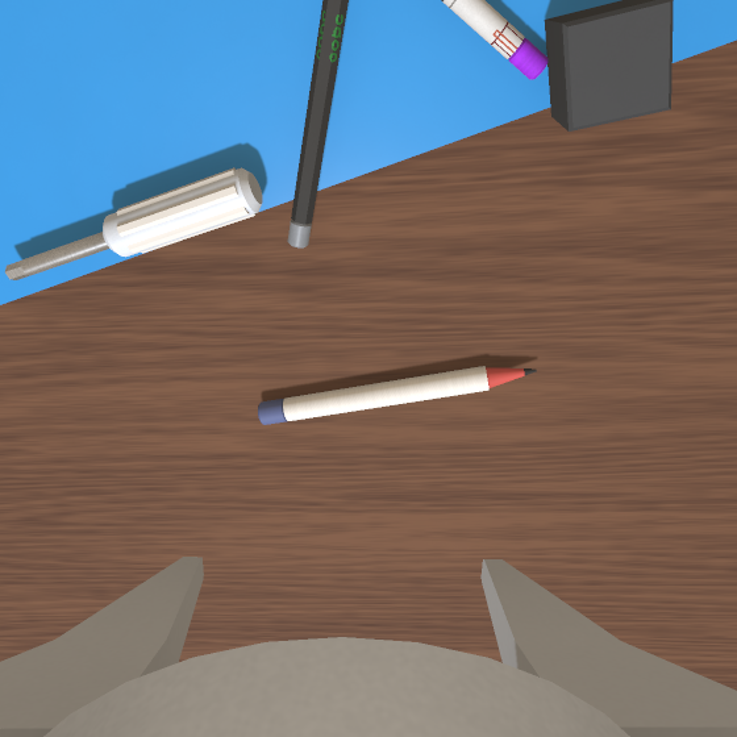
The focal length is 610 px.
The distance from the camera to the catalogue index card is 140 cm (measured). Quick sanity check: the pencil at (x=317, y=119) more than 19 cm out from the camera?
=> Yep.
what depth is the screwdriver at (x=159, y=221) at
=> Approximately 27 cm.
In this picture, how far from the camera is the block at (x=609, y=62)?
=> Approximately 21 cm.
